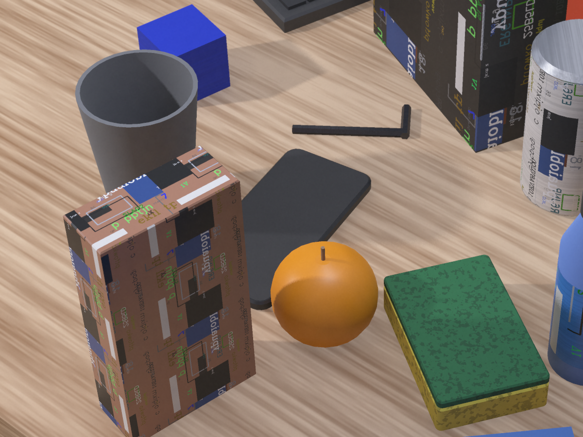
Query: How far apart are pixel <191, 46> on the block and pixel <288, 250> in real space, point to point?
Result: roughly 19cm
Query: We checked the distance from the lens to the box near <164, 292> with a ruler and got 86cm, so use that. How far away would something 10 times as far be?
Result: 860cm
